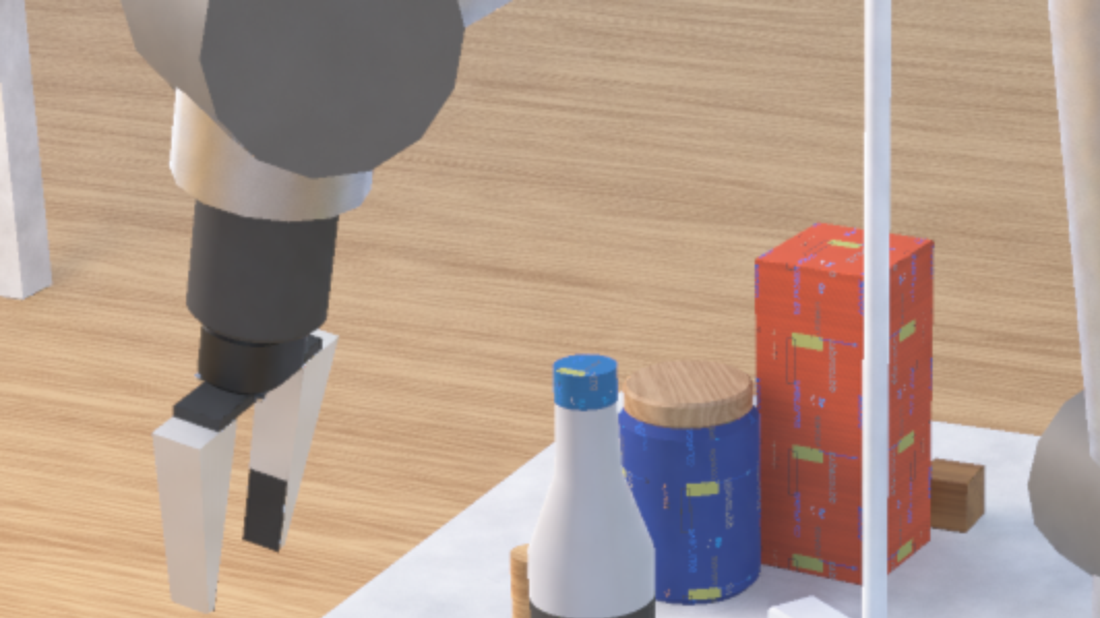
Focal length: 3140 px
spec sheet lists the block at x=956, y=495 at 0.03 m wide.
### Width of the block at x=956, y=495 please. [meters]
0.03 m.

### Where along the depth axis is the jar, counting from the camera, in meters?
Approximately 1.64 m.

